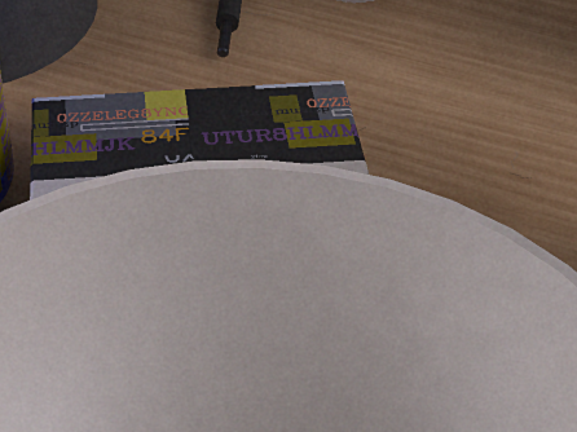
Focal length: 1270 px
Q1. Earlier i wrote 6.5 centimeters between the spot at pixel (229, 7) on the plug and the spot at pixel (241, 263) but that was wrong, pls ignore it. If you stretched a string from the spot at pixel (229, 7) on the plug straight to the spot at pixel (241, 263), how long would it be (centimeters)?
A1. Roughly 15.8 centimeters in a straight line.

